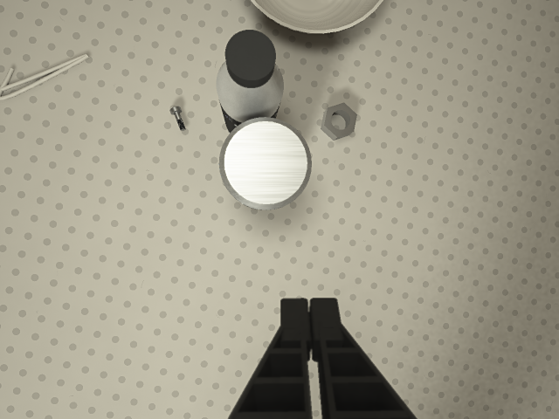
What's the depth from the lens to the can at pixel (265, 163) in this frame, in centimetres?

23.3 centimetres

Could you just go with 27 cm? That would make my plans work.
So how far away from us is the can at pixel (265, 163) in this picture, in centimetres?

23.3 centimetres

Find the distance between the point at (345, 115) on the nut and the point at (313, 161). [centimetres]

5.8 centimetres

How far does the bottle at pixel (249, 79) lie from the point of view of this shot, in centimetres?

19.7 centimetres

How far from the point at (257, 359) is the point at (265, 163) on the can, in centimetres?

22.7 centimetres

